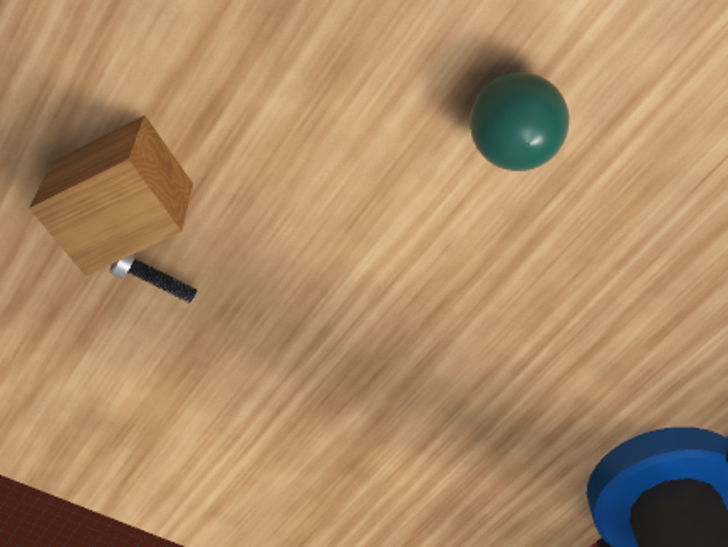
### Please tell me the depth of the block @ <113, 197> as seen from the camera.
0.366 meters.

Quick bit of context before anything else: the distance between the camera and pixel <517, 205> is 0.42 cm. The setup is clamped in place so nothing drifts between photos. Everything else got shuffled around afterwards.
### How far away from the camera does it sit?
It looks closer to 0.42 meters, so I'd double-check that 0.42 cm.

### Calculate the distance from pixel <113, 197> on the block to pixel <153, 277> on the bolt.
0.067 meters.

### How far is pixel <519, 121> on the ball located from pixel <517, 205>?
0.072 meters.

